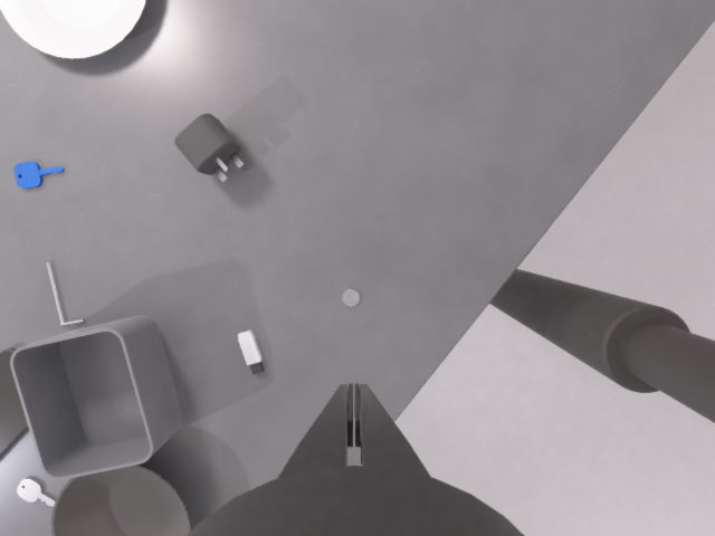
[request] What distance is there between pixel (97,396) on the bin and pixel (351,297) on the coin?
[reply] about 30.1 centimetres
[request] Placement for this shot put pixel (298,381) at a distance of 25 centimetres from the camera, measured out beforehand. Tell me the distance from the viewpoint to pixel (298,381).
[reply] 25 centimetres
